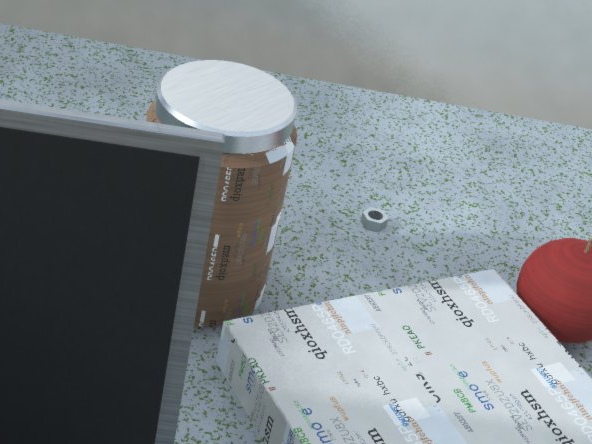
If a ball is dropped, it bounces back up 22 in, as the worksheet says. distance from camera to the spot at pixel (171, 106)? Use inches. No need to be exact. 26 in.
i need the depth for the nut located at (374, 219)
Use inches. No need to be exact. 33 in.
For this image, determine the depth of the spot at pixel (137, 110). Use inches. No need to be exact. 36 in.
